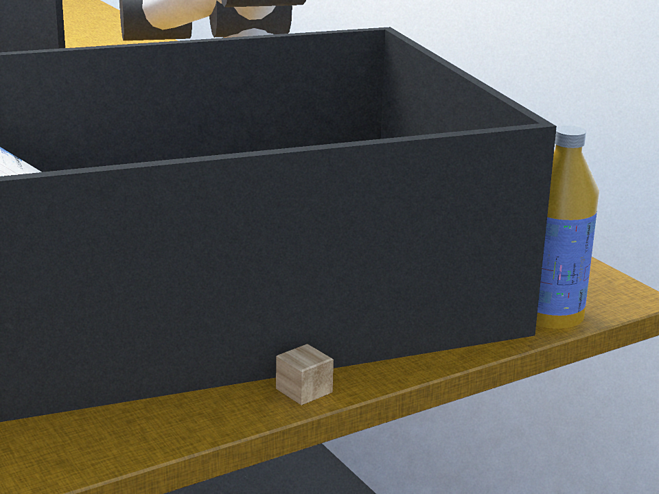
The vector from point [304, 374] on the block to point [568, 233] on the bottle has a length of 12.1 inches.
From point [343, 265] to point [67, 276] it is 9.8 inches.
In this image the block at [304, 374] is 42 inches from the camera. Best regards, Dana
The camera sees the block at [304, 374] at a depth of 42 inches.
